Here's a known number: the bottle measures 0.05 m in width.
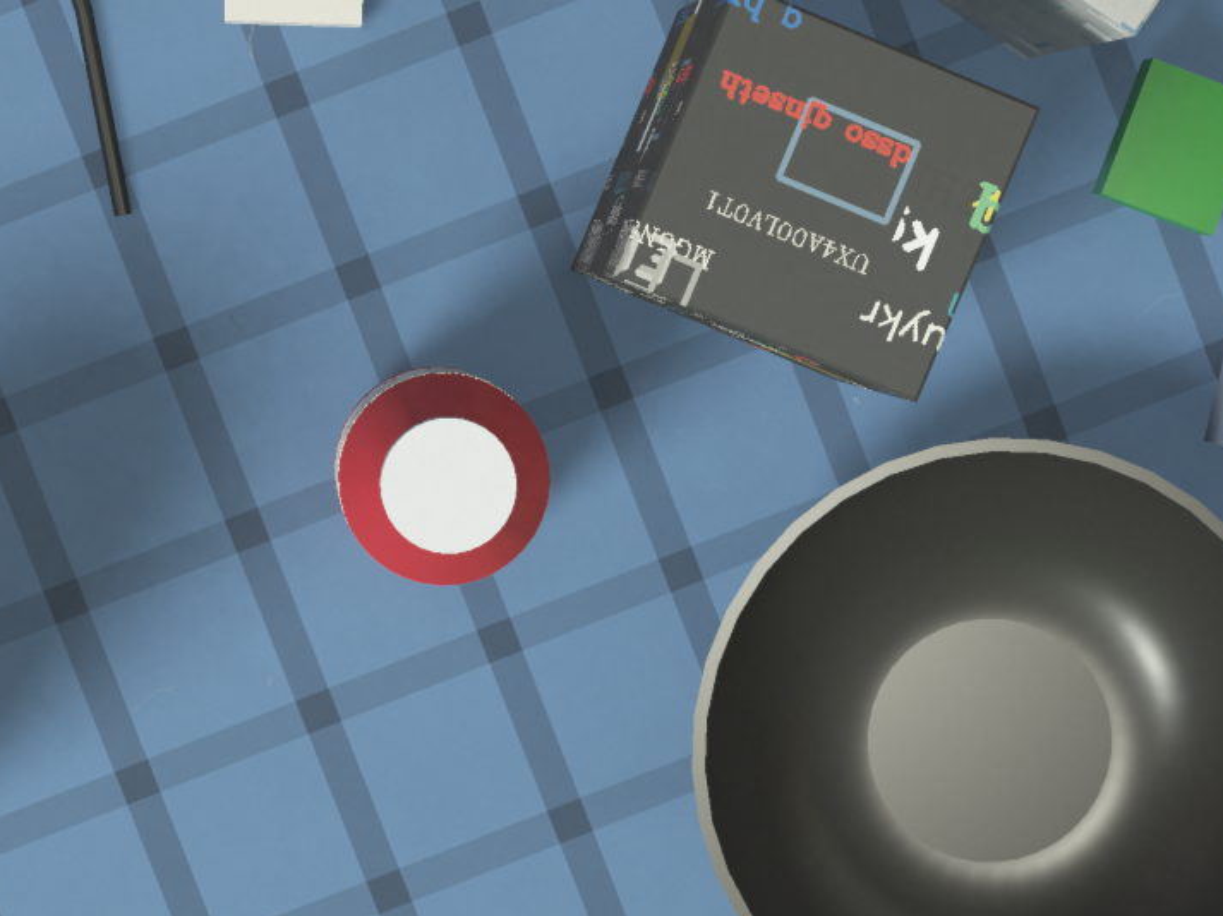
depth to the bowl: 1.61 m
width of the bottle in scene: 0.05 m
